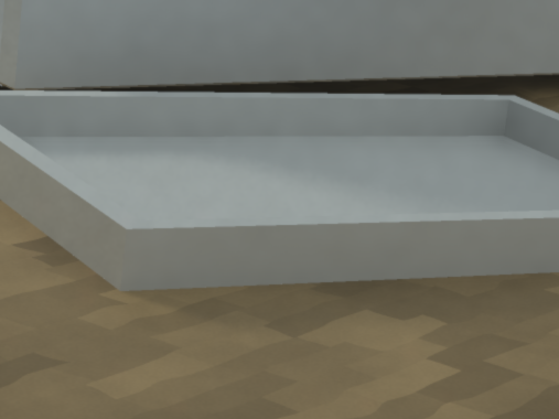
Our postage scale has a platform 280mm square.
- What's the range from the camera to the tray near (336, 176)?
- 696mm
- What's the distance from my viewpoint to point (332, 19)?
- 817mm
